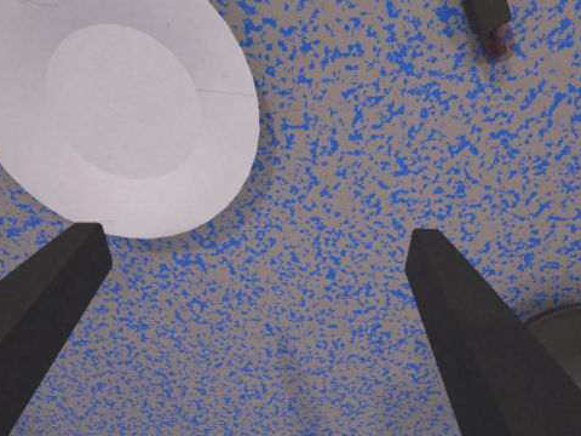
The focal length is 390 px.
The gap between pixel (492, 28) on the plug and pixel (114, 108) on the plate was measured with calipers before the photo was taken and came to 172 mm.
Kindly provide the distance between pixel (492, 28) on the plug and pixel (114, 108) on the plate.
172 mm

